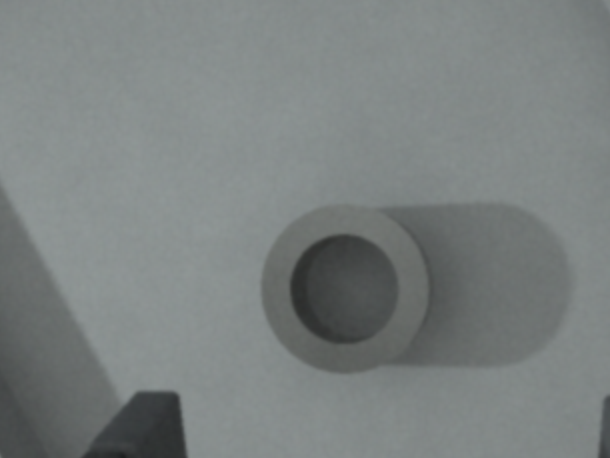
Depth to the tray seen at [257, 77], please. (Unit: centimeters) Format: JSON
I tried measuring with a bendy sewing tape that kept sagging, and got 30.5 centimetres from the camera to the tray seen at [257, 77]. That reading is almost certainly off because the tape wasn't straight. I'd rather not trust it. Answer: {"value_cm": 23.9}
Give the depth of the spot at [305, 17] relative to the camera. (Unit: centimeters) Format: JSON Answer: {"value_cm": 23.6}
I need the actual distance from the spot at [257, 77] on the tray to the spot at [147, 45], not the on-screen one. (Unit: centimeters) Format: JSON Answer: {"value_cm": 3.7}
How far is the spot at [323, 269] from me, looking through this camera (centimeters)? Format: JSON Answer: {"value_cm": 23.1}
